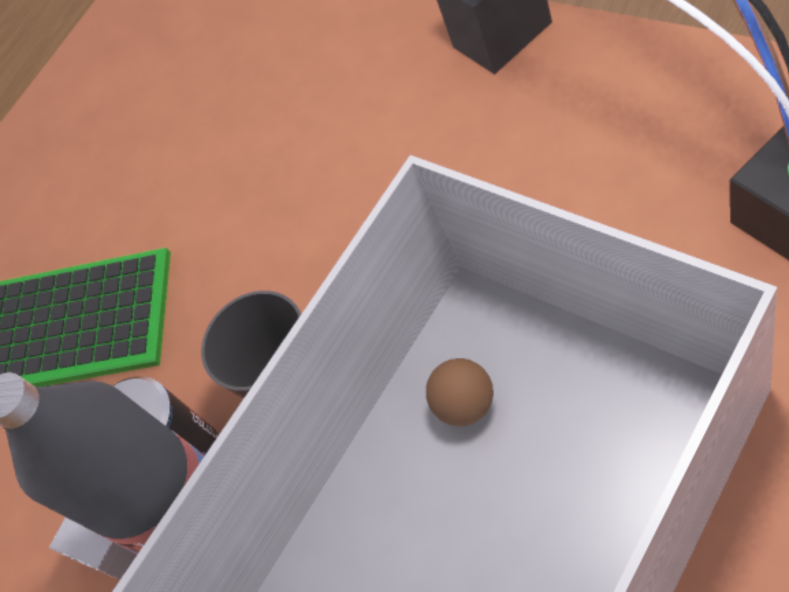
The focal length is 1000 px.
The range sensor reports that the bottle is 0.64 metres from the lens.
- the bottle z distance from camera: 0.64 metres
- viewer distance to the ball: 0.812 metres
